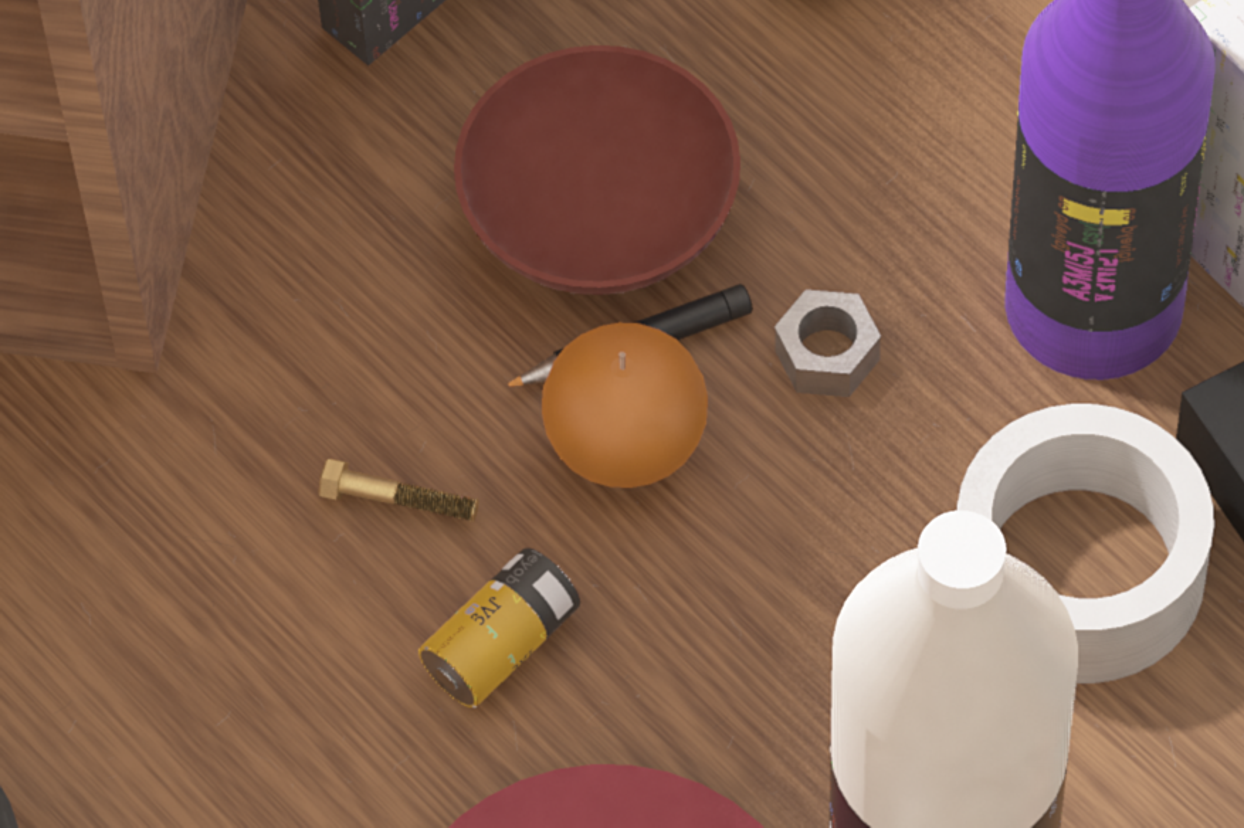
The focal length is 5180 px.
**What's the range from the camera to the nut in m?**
2.18

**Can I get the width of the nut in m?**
0.04

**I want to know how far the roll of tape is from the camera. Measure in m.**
2.13

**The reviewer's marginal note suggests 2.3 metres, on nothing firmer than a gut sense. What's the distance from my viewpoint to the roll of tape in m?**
2.13

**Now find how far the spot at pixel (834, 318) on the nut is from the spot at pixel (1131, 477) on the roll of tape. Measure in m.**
0.15

